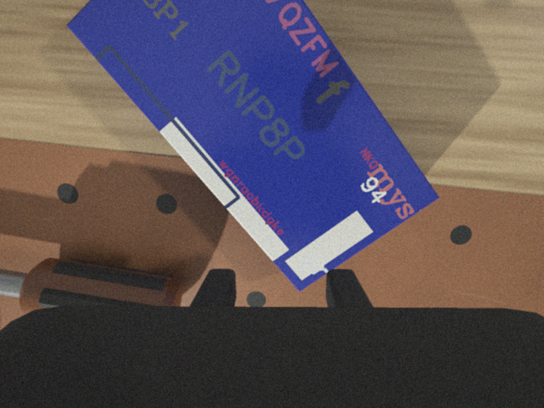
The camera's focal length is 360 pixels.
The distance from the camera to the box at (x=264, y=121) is 12 centimetres.
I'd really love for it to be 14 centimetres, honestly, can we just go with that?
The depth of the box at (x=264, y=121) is 12 centimetres.
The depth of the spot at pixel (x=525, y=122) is 13 centimetres.
